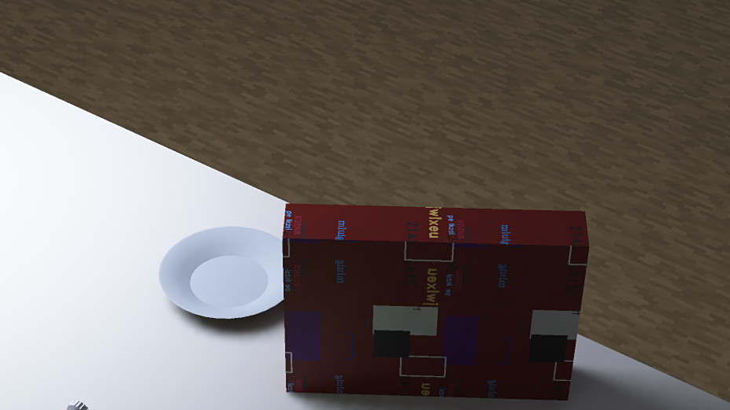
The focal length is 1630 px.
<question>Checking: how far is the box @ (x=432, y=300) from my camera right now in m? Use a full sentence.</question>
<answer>In camera coordinates, the box @ (x=432, y=300) has a depth of 1.59 m.</answer>
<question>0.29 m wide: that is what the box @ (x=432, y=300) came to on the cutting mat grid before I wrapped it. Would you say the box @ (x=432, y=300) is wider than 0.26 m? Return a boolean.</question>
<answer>True</answer>
